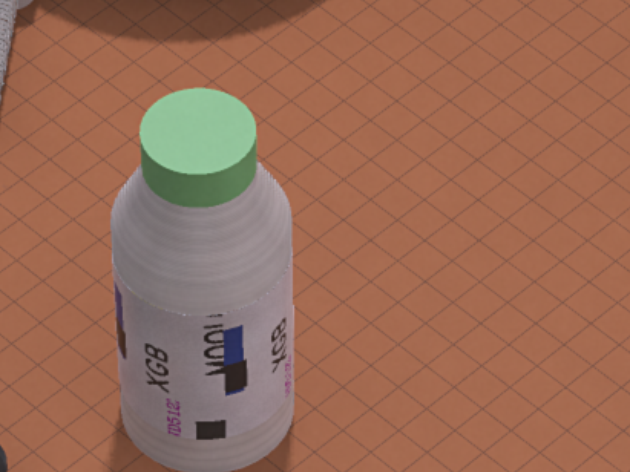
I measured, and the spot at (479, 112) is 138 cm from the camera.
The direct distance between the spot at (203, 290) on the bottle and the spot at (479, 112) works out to 17 cm.
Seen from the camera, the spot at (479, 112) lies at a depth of 138 cm.
